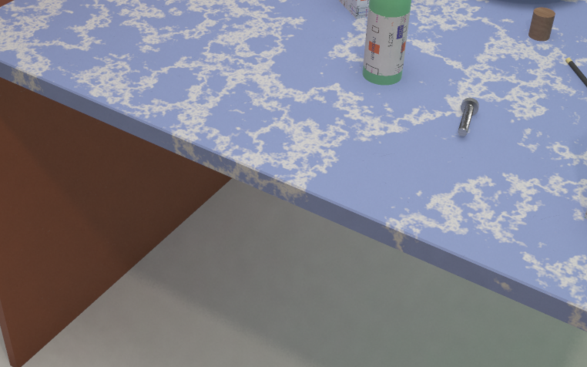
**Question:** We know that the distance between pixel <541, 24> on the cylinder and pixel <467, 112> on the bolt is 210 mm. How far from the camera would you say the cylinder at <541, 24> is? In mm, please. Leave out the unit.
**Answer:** 997

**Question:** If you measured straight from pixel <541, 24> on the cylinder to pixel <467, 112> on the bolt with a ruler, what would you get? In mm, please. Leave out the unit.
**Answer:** 210

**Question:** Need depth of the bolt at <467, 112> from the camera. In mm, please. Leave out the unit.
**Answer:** 865

